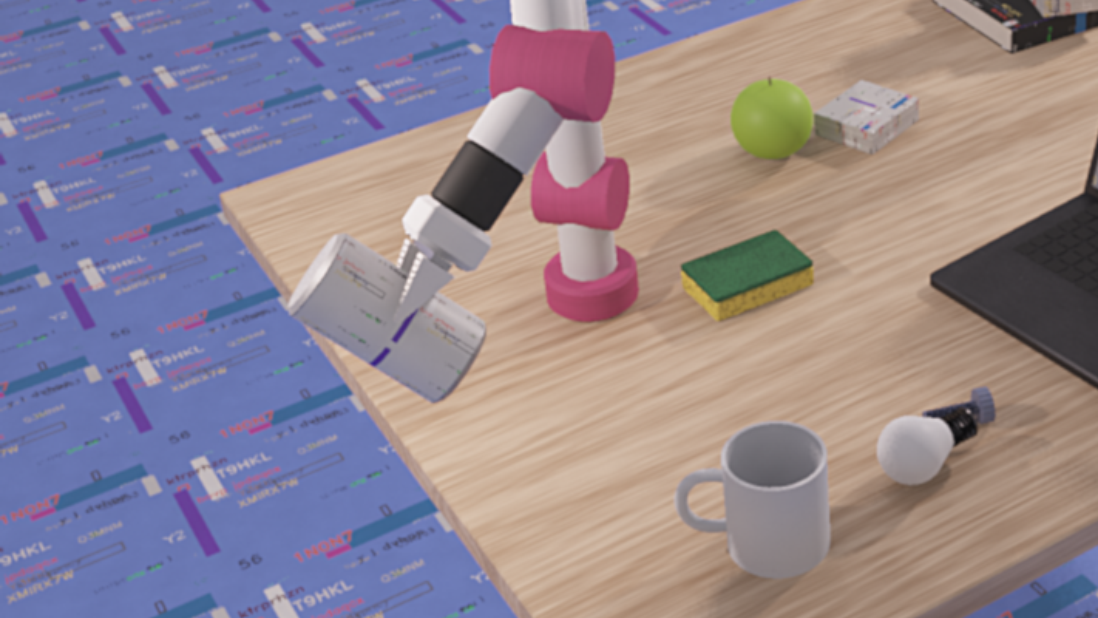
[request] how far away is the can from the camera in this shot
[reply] About 120 cm.
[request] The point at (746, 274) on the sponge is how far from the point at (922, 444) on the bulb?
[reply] About 30 cm.
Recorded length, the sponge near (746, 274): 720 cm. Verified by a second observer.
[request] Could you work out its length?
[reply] I think there's been a mix-up: it looks like 11 cm, not 720 cm.
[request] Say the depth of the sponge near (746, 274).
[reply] About 162 cm.
